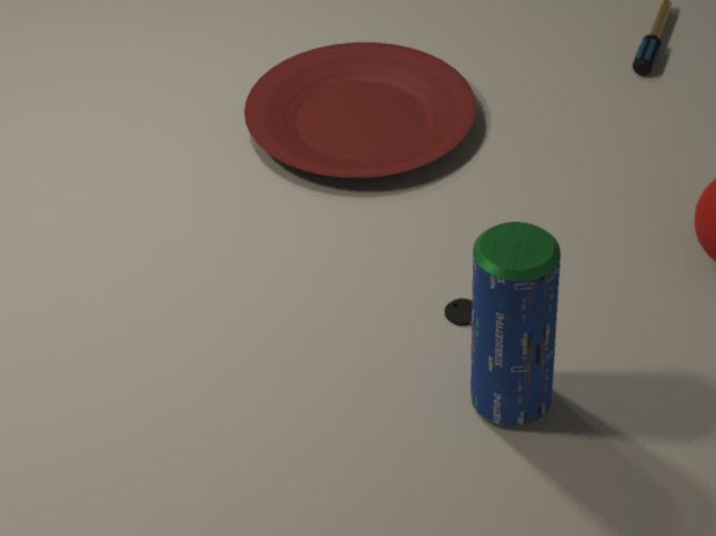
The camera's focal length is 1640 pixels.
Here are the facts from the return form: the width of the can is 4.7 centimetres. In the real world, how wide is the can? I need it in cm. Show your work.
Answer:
True size: about 4.7 cm (from the question)
There's nothing to calculate: the width is 4.7 cm.
